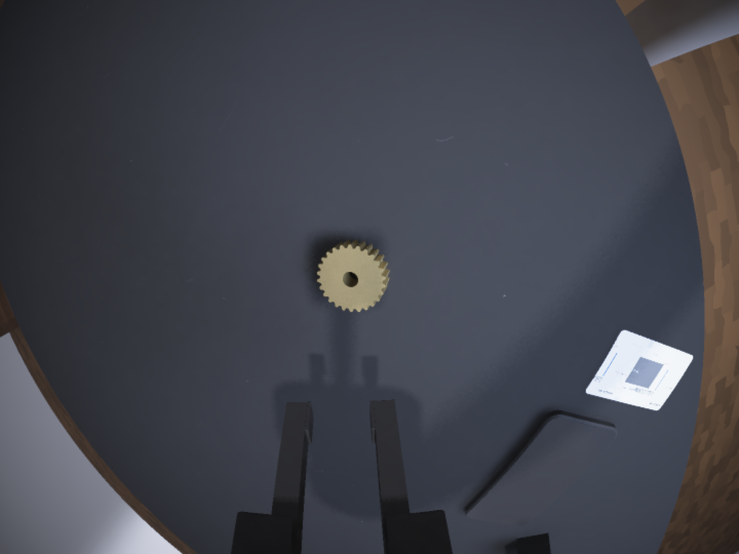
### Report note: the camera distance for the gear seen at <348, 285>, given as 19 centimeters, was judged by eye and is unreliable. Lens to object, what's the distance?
20 centimeters

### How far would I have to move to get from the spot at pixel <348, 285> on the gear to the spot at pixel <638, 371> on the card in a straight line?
22 centimeters

